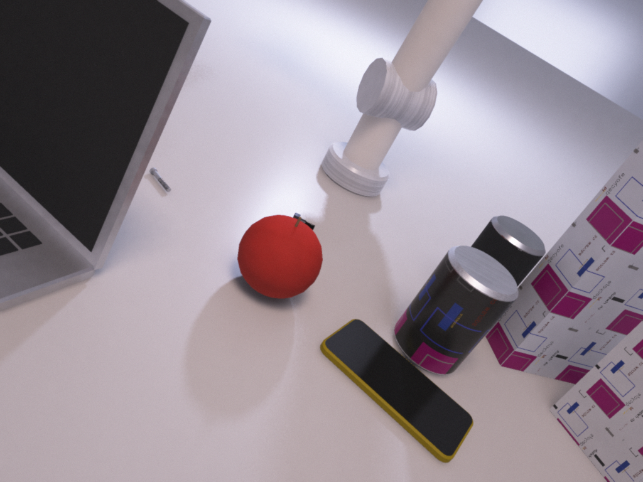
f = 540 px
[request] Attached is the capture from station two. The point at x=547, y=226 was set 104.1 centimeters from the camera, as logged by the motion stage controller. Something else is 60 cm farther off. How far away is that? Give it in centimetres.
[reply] 164.1 cm
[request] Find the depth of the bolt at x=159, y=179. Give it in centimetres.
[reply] 57.1 cm
